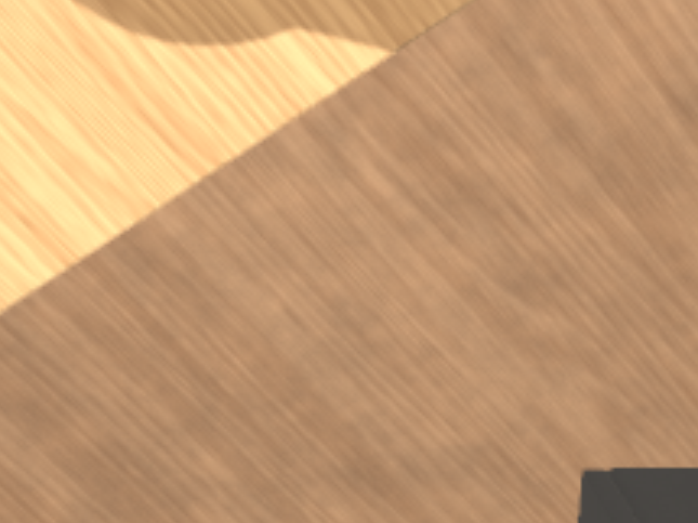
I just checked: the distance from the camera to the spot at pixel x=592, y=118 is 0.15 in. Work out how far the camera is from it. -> Roughly 44.9 in. The 0.15 in figure must have the wrong number or unit.
